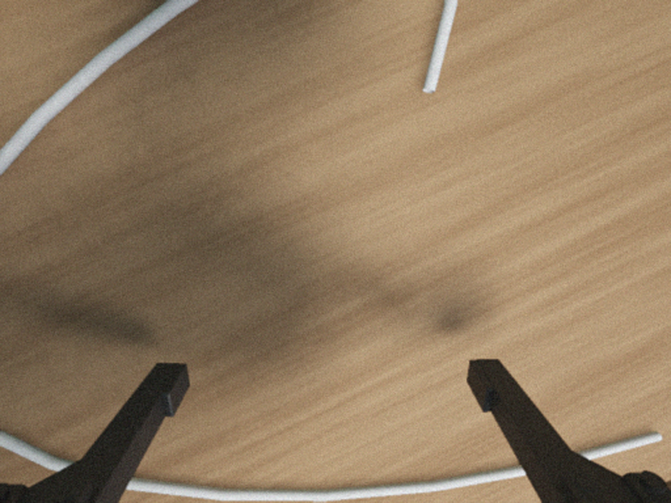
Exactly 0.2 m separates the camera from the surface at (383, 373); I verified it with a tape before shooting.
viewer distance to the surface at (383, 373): 0.2 m.
